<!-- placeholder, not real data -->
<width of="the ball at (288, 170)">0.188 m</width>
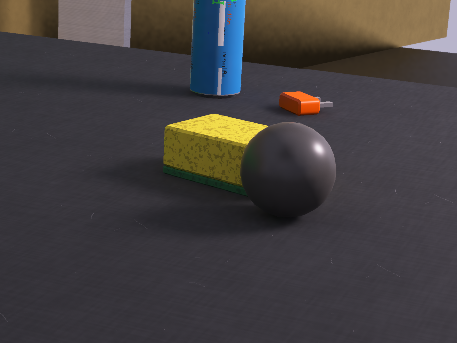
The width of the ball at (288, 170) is 0.065 m.
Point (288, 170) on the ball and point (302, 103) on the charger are 0.343 m apart.
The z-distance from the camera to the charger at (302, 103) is 1.073 m.
